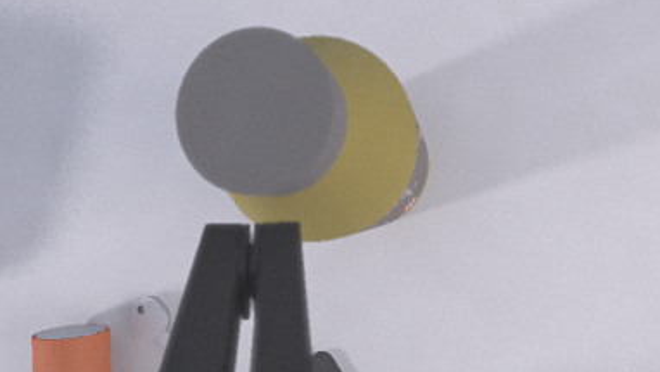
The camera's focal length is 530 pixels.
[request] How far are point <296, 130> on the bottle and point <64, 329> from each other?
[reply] ~202 mm
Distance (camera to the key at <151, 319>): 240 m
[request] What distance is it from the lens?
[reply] Roughly 241 mm. The 240 m figure must have the wrong number or unit.
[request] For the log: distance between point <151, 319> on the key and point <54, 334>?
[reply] ~42 mm
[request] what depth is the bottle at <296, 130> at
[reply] ~92 mm
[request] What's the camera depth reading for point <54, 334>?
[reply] ~228 mm
